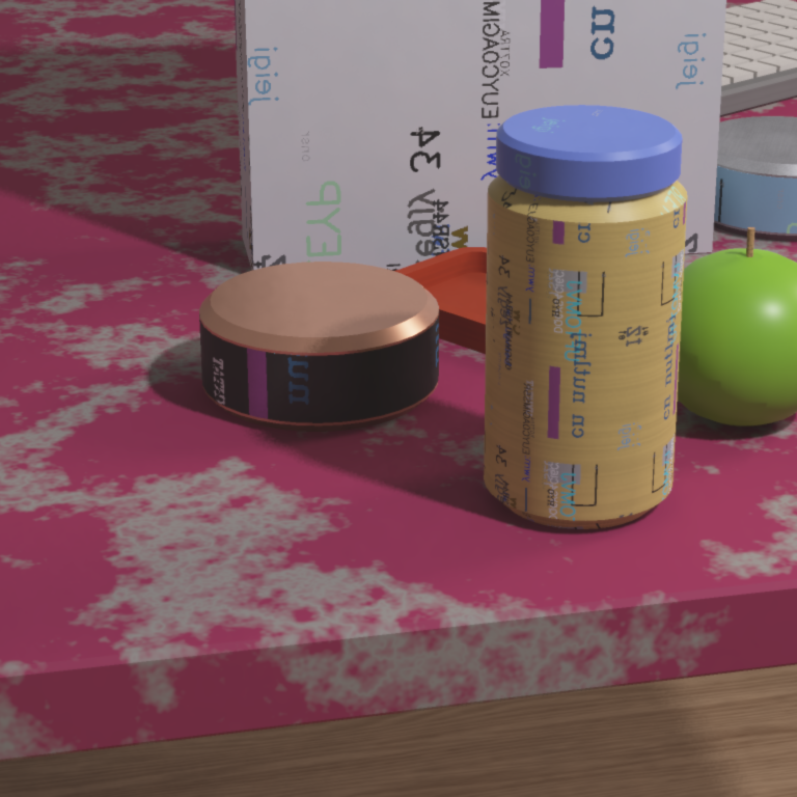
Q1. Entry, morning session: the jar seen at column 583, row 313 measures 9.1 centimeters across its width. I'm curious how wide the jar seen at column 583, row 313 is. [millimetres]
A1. According to the information above, 91 mm.

